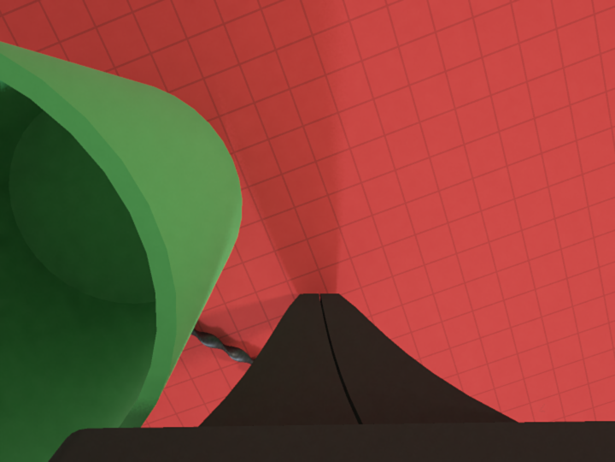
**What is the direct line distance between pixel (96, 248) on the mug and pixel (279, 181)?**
6.6 centimeters.

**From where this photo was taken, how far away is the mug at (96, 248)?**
13.3 centimeters.

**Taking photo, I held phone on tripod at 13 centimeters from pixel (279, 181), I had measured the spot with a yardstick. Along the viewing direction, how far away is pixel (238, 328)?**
14.3 centimeters.

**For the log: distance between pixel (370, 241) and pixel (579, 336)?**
9.1 centimeters.

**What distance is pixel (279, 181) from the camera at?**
13 centimeters.

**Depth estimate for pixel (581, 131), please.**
12.9 centimeters.

